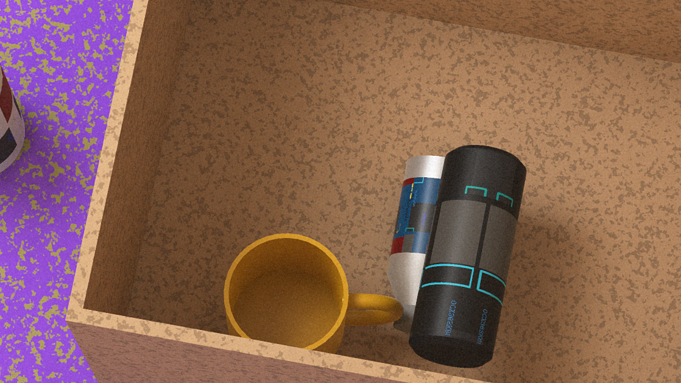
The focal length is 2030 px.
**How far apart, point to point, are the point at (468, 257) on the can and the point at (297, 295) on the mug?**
It's about 0.14 m.

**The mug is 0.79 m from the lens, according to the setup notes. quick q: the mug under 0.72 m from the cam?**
No.

